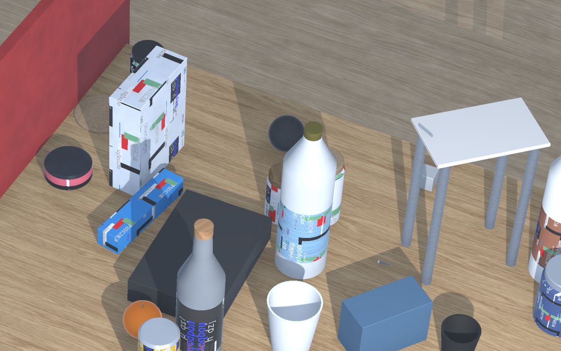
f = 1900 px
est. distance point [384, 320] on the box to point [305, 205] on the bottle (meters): 0.23
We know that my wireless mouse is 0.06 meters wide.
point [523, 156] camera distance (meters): 4.44
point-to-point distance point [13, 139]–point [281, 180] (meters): 0.47
